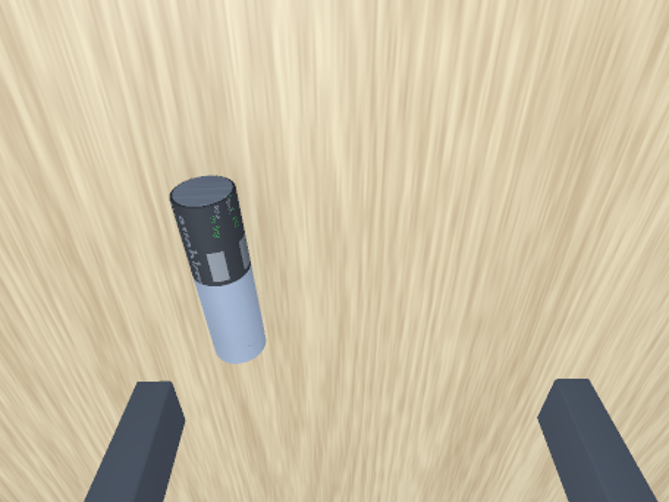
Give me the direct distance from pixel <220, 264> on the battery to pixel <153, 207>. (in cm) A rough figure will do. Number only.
2

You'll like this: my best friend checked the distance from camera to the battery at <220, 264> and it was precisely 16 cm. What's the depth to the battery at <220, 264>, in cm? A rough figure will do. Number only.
16

